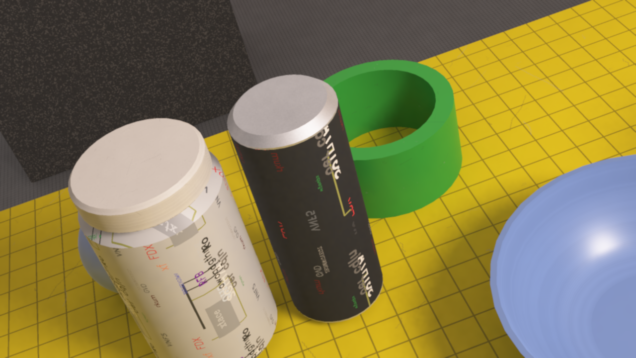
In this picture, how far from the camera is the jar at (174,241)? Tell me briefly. Roughly 372 mm.
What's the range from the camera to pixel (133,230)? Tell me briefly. Close to 367 mm.
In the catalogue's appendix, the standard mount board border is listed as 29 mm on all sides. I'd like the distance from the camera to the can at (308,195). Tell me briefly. About 388 mm.
